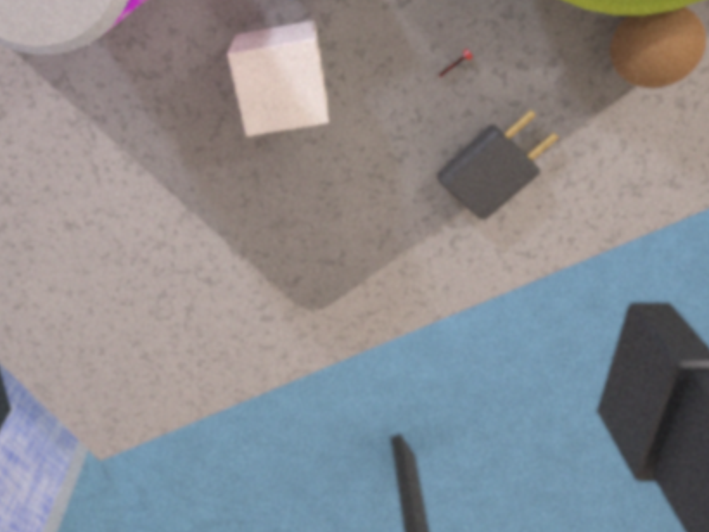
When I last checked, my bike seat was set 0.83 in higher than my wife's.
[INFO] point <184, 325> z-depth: 16 in
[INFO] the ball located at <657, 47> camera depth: 12 in
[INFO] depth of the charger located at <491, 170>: 14 in
